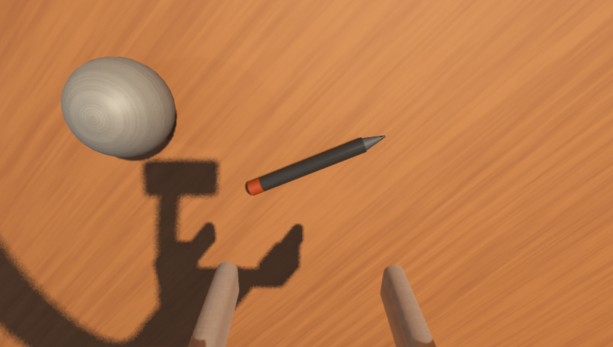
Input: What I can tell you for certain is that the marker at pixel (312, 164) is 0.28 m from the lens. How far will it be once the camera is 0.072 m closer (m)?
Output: Going by the figure you gave, it's 0.208 m.
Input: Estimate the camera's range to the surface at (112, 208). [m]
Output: The camera is 0.309 m from the surface at (112, 208).
